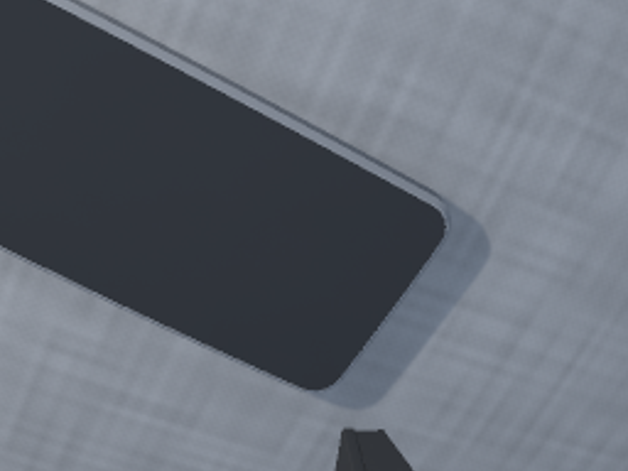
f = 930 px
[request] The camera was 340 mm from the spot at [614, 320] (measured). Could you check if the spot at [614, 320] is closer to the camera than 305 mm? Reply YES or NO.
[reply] NO
